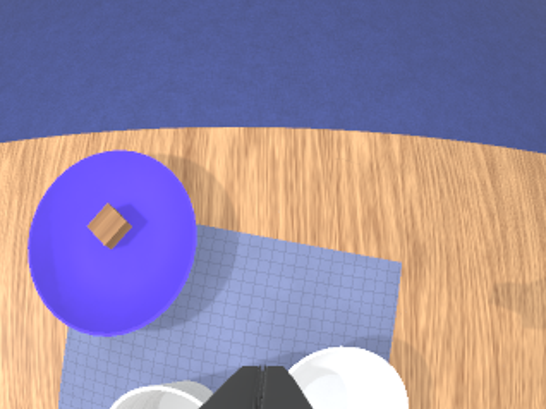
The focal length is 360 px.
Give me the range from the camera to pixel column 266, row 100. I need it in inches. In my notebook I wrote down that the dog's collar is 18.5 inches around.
45.3 inches
